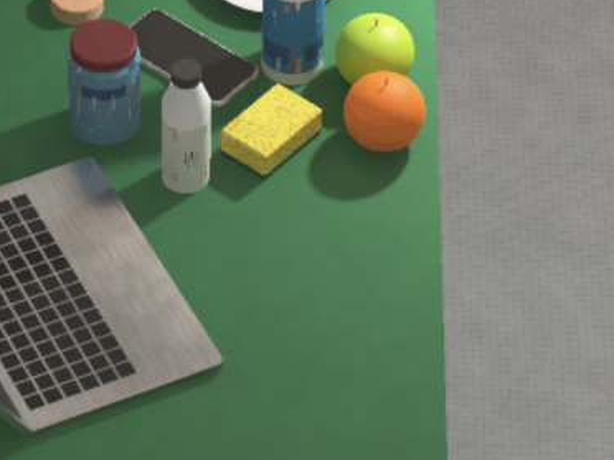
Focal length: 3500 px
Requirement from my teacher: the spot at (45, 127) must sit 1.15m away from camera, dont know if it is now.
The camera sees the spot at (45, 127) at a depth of 3.58m.
